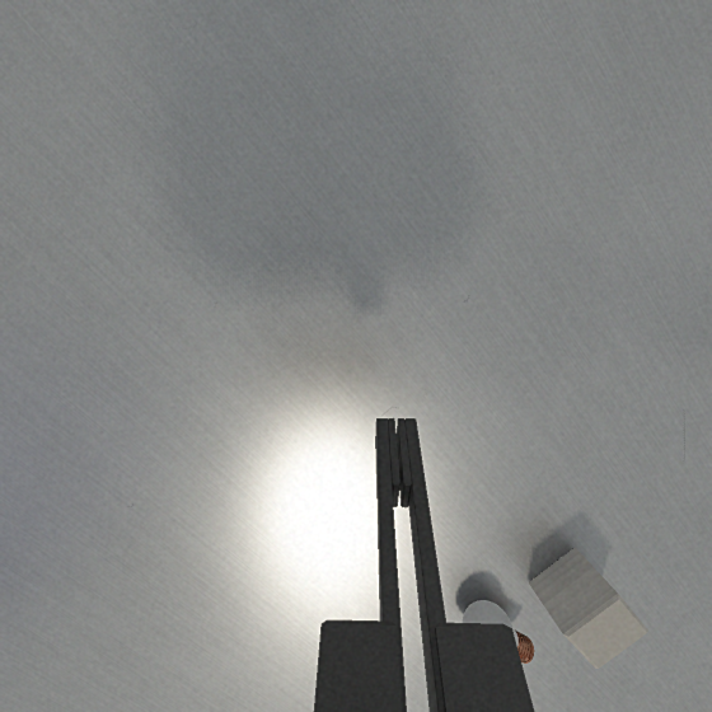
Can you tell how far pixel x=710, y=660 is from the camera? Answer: 0.223 metres
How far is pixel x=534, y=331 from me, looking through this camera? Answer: 0.16 metres
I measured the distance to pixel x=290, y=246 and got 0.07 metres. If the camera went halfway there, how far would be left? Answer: 0.035 metres
